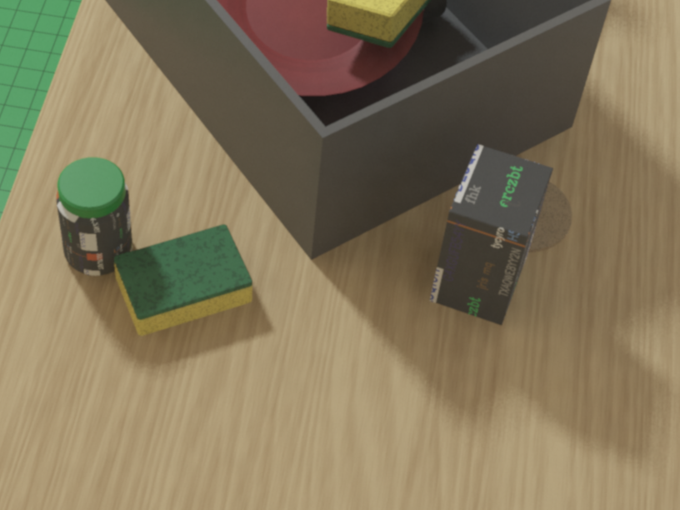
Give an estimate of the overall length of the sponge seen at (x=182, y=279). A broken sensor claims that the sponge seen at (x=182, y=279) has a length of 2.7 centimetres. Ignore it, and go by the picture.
I'd put the sponge seen at (x=182, y=279) at 10.9 centimetres.
